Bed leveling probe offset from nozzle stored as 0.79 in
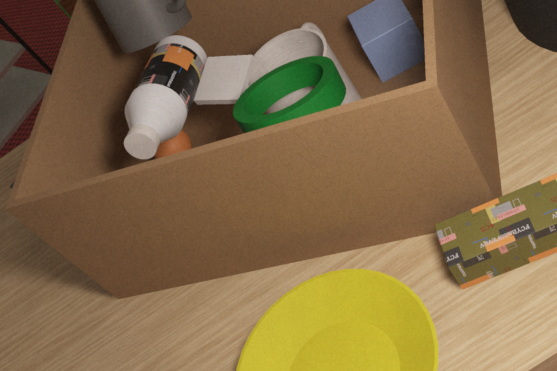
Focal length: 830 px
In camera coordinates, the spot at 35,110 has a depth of 100 in.
